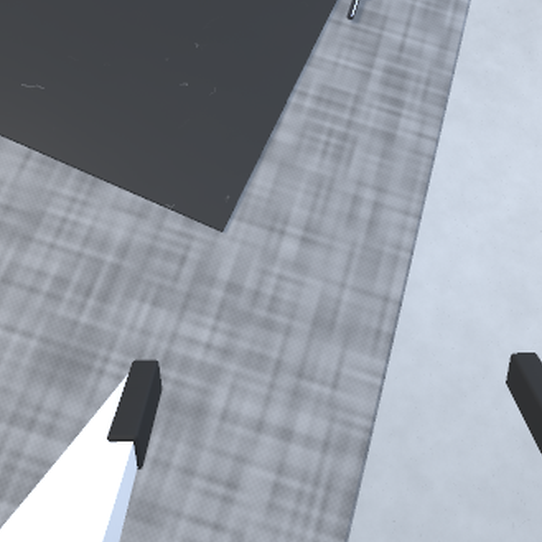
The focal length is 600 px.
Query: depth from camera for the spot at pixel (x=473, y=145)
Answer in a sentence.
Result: The camera sees the spot at pixel (x=473, y=145) at a depth of 1195 mm.
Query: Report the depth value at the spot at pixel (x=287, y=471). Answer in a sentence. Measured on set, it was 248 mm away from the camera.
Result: In camera coordinates, the spot at pixel (x=287, y=471) has a depth of 248 mm.
